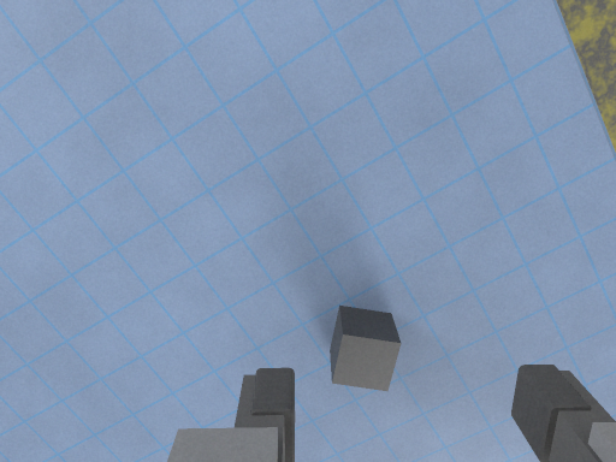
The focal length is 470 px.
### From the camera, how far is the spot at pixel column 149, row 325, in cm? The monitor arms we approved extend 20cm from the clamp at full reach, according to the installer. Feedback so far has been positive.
17.1 cm

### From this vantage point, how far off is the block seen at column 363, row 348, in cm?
15.1 cm

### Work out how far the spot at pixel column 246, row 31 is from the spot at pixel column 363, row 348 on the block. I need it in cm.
10.4 cm

